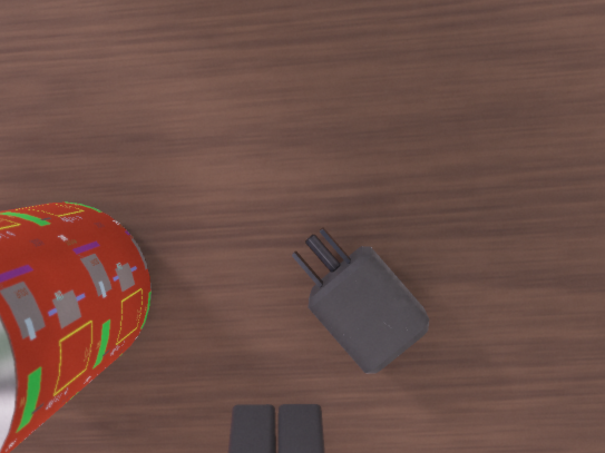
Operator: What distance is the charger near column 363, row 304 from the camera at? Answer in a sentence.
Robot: Seen from the camera, the charger near column 363, row 304 lies at a depth of 9.7 in.
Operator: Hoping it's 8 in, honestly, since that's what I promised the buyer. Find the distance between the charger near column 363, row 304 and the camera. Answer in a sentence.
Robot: The camera is separated from the charger near column 363, row 304 by 9.7 in.
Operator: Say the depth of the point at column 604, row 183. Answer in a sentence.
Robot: The point at column 604, row 183 sits 10.5 in from the camera.
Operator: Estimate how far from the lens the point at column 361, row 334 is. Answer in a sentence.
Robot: The camera sees the point at column 361, row 334 at a depth of 9.8 in.
